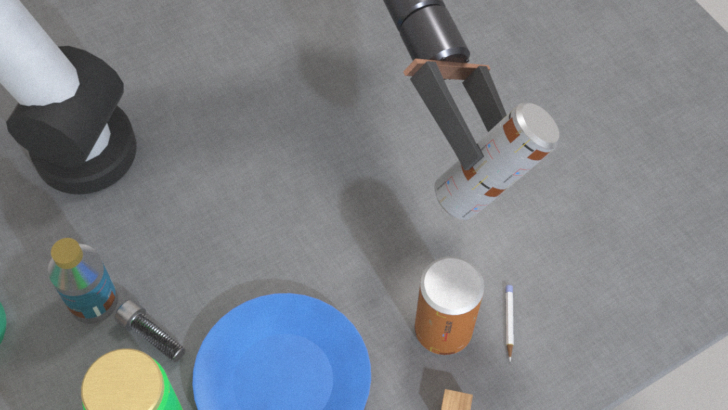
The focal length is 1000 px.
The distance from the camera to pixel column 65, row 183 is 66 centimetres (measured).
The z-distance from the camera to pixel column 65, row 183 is 66 centimetres.
